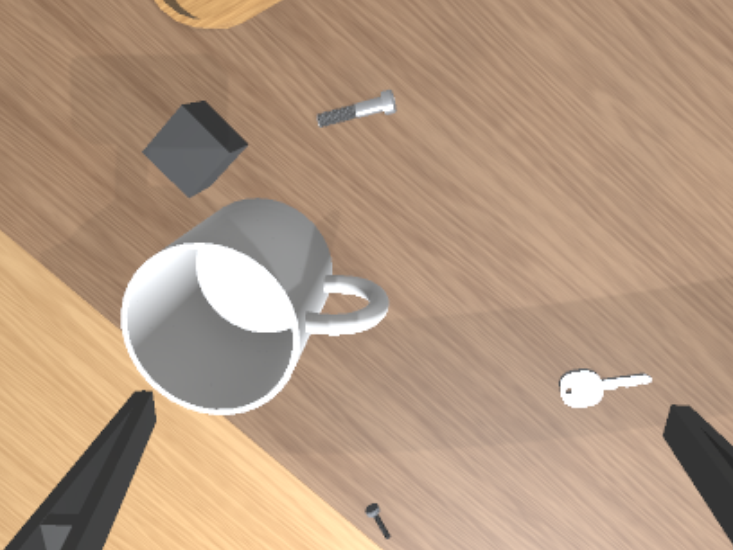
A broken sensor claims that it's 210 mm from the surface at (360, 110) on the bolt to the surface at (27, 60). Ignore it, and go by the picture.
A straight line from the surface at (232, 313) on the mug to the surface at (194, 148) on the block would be 109 mm long.
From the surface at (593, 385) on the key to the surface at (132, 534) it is 1142 mm.
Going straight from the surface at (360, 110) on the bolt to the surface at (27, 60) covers 197 mm.
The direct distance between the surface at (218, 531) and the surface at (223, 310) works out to 972 mm.
